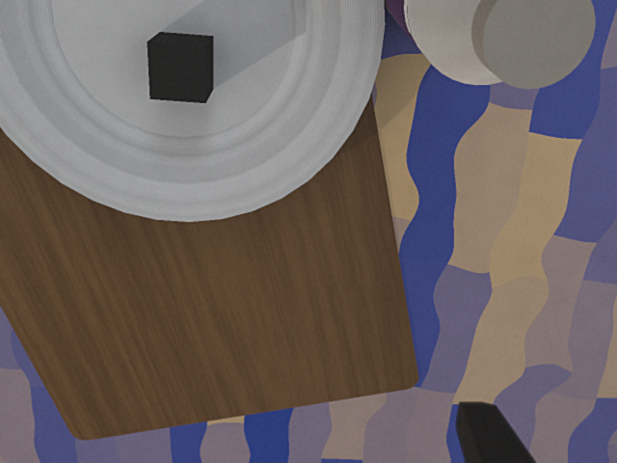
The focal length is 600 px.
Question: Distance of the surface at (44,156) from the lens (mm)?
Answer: 327 mm

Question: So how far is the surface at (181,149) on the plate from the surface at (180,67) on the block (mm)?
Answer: 59 mm

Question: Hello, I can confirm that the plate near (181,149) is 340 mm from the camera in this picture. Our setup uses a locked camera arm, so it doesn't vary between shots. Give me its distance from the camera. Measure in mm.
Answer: 340 mm

